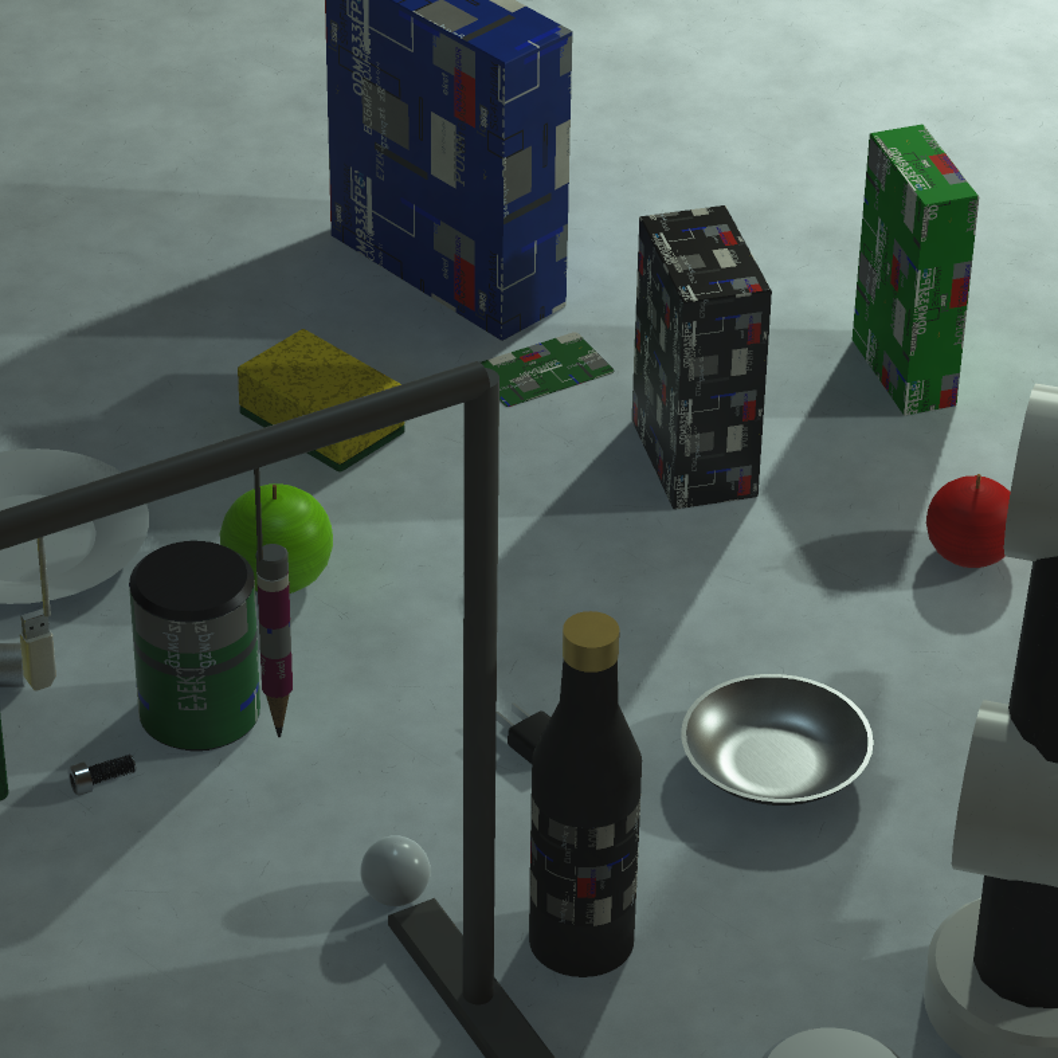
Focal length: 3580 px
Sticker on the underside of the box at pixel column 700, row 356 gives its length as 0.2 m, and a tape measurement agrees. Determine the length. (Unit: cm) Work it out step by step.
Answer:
Physical size ≈ 20.0 cm (given)
Answer: 20.0 cm
